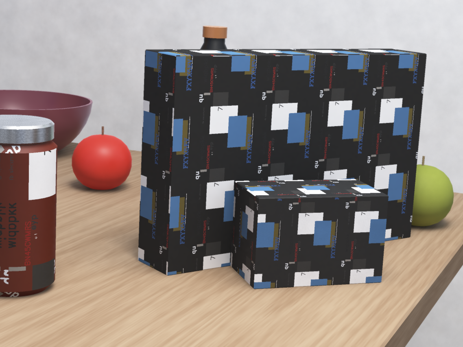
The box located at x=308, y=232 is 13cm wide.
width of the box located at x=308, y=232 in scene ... 13cm.
